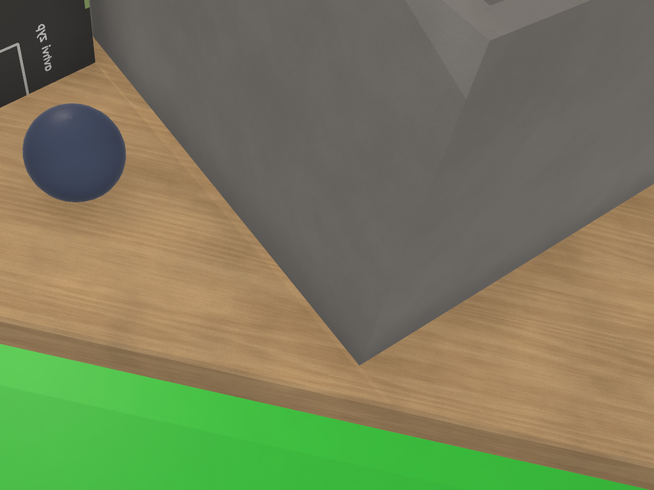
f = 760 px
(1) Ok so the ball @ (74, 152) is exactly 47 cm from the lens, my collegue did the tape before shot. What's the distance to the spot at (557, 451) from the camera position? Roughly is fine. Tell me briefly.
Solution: Depth: 47 cm.
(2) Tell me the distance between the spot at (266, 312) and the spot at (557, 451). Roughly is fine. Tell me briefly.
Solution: Straight line: 20 cm.
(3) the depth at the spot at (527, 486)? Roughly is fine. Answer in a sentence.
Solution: The depth is 147 cm.
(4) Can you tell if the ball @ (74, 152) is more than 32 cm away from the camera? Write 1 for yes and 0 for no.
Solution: 1
